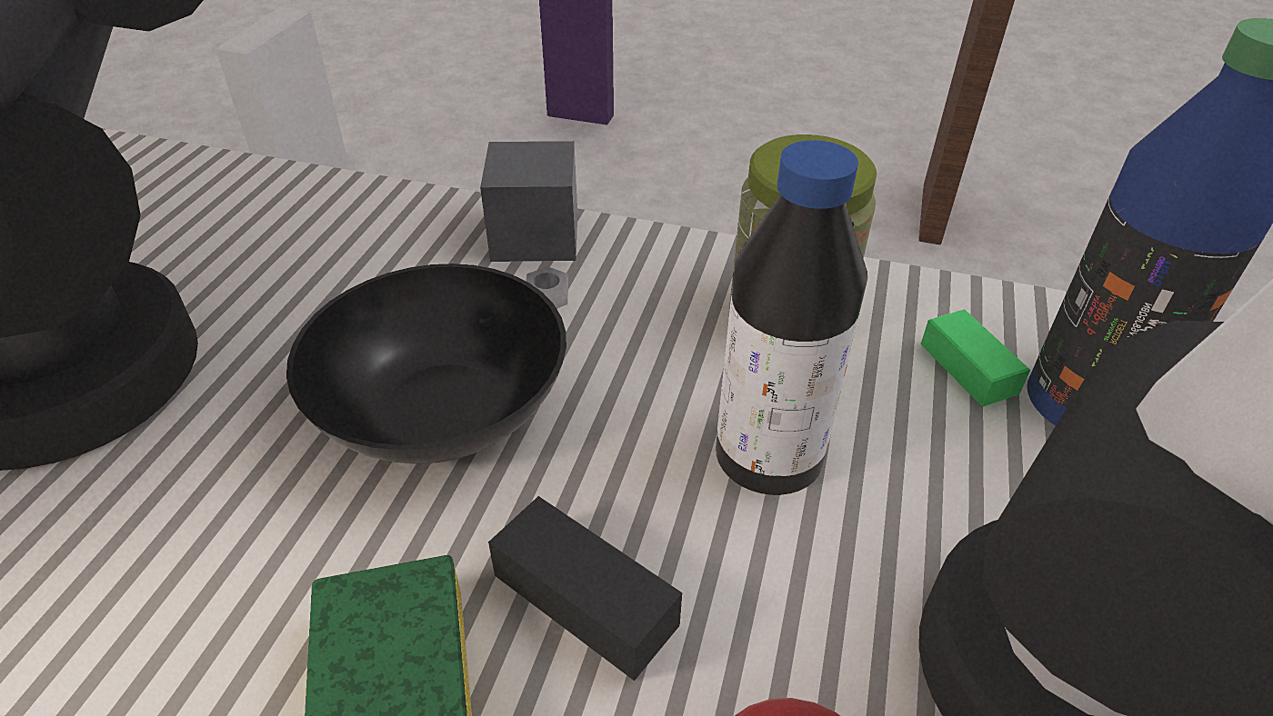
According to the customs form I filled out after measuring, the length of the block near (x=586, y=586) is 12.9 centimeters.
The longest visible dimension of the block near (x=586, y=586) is 12.9 centimeters.
